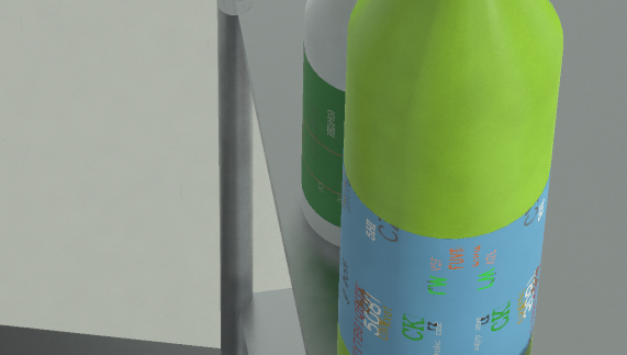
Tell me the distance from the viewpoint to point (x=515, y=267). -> 152 cm
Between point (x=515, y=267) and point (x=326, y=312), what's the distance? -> 16 cm
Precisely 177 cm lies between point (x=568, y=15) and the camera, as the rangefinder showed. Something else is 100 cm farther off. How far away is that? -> 277 cm
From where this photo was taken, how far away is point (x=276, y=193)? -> 170 cm
